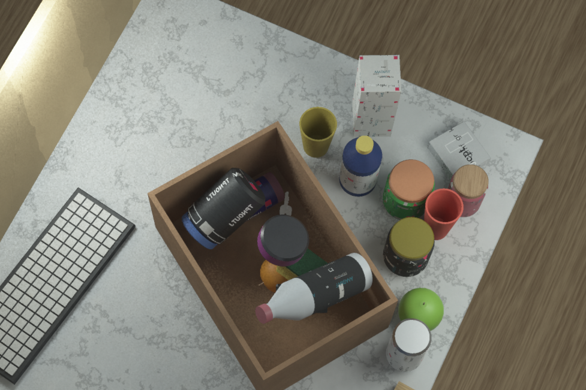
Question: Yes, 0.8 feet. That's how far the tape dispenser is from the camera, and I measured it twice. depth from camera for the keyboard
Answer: 7.3 feet

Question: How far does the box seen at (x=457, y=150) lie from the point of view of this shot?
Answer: 7.5 feet

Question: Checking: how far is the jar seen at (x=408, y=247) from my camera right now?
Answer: 7.1 feet

